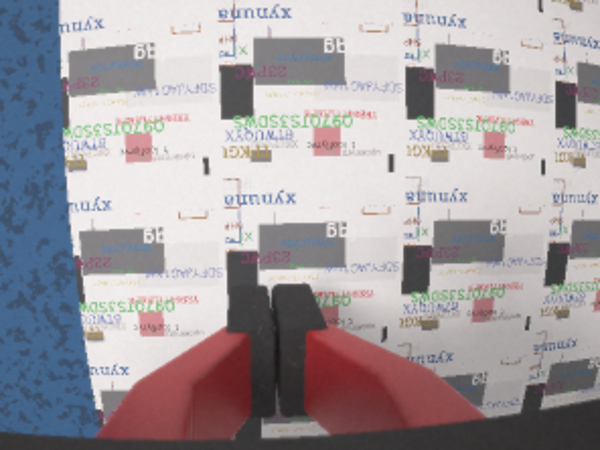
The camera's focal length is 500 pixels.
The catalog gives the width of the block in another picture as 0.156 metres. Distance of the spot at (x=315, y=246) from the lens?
0.151 metres.
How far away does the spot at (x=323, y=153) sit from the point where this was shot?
0.146 metres.
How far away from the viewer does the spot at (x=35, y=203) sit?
0.138 metres.
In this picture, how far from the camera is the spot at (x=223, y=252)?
0.148 metres.
